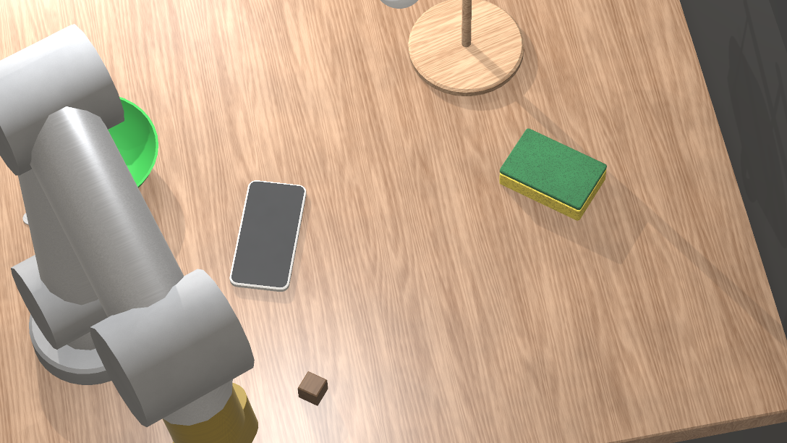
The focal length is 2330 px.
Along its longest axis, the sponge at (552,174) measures 0.11 metres.
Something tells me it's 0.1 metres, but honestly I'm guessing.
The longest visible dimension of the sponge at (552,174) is 0.11 metres.
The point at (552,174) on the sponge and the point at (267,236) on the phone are 0.34 metres apart.
